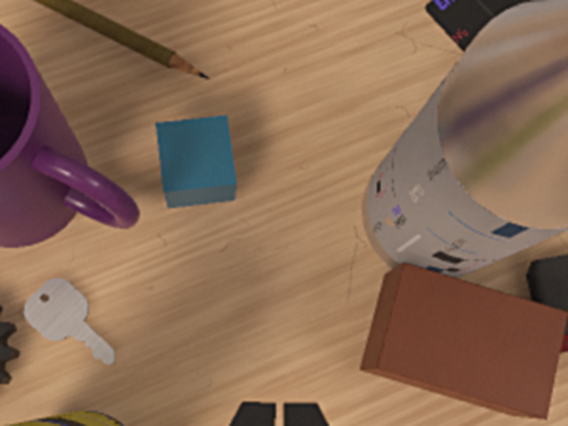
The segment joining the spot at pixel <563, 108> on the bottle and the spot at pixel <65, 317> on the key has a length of 24 cm.
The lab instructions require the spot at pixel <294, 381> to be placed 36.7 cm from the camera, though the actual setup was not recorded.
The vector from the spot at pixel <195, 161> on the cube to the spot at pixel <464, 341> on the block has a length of 14 cm.
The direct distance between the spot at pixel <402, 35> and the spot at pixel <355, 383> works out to 17.9 cm.
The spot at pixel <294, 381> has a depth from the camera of 35.4 cm.
